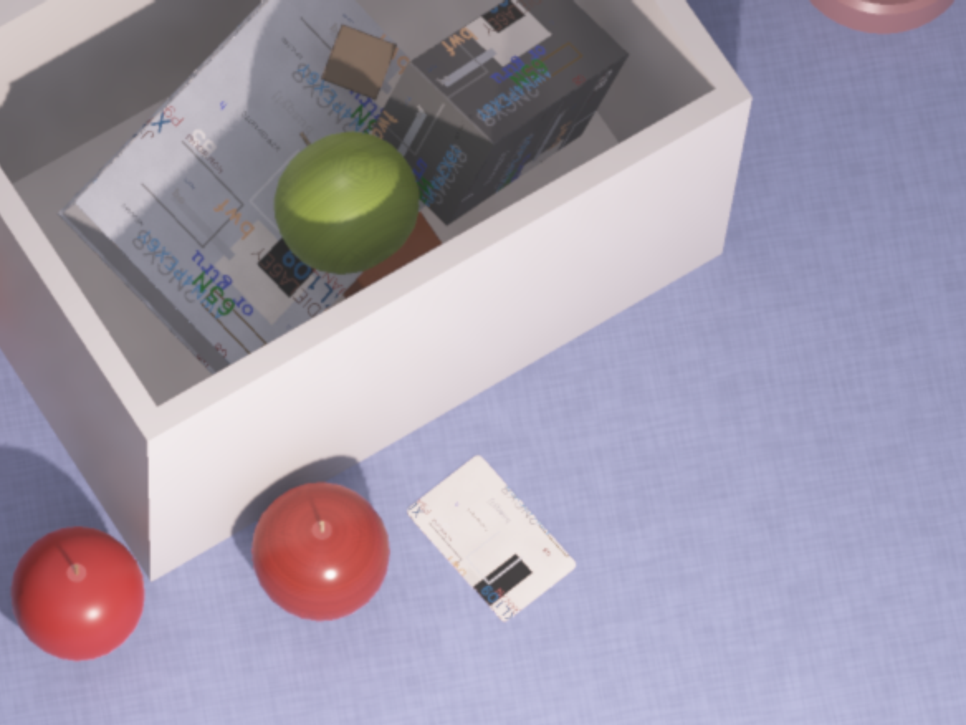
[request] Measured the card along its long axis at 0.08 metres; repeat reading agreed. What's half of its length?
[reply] 0.04 metres
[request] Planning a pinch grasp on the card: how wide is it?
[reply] ~0.05 metres
